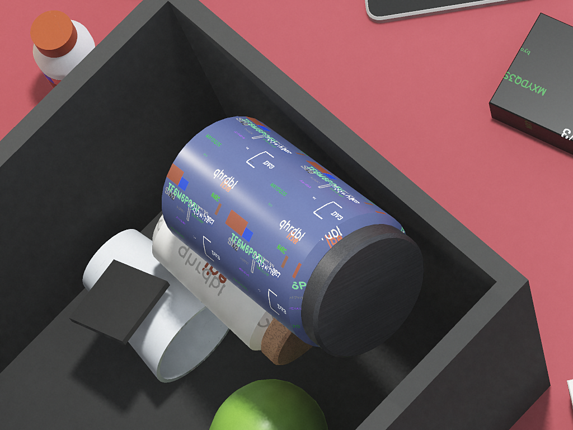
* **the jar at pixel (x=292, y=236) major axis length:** 0.17 meters
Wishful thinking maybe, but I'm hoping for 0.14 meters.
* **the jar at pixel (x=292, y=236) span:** 0.17 meters
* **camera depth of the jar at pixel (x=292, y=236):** 1.2 meters
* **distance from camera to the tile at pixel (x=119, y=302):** 1.39 meters
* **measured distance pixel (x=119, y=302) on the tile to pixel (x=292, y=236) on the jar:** 0.22 meters
